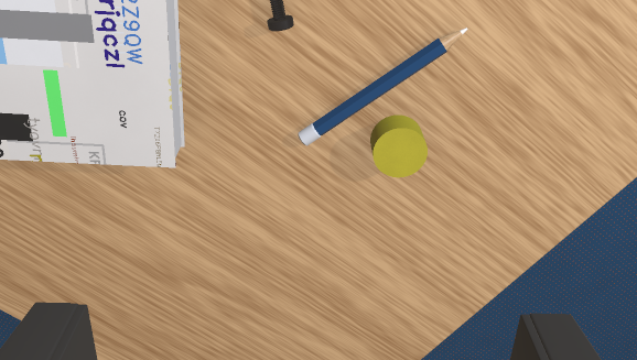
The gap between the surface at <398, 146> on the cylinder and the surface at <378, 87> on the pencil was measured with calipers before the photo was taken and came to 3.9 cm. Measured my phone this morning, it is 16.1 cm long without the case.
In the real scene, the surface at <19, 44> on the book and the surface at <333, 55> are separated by 18 cm, point to point.
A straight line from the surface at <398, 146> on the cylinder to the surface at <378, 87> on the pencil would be 3.9 cm long.
